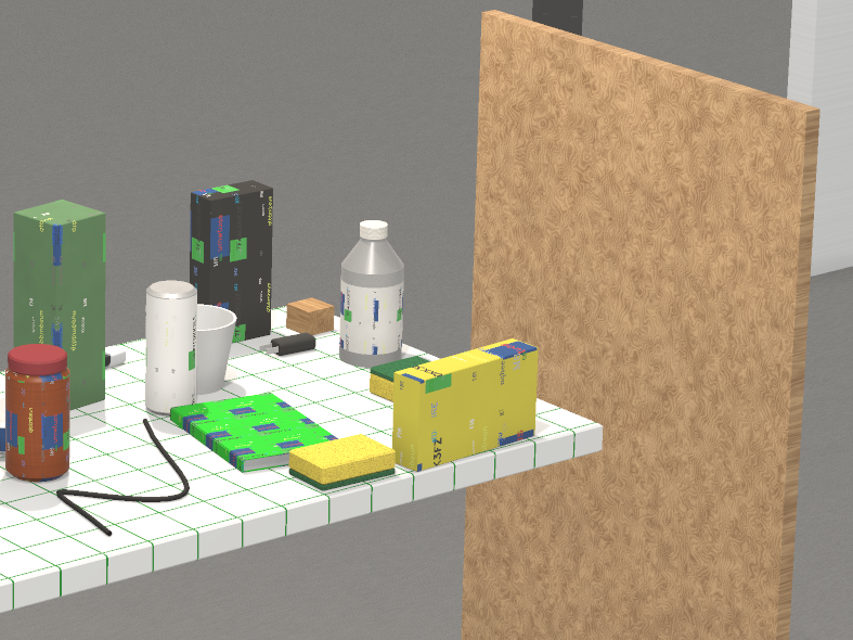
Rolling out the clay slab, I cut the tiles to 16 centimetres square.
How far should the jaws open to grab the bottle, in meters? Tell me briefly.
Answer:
The physical width of the bottle comes out to 0.07 metres.
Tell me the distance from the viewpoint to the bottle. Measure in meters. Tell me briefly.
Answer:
The z-distance from the camera to the bottle is 4.41 metres.
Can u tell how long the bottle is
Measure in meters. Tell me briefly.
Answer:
The true length of the bottle, not its pixel size, is 0.16 metres.
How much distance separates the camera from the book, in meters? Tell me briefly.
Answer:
Along the camera's viewing axis, the book is 4.2 metres out.
